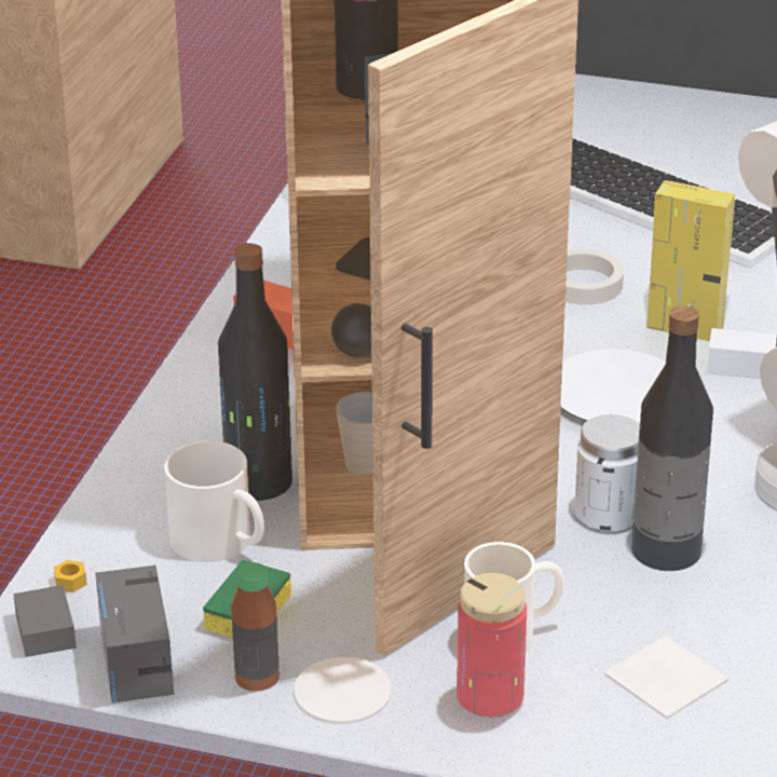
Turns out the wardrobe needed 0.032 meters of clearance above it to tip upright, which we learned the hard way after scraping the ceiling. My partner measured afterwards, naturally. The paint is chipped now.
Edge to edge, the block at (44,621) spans 0.05 meters.
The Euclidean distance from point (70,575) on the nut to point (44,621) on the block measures 0.09 meters.
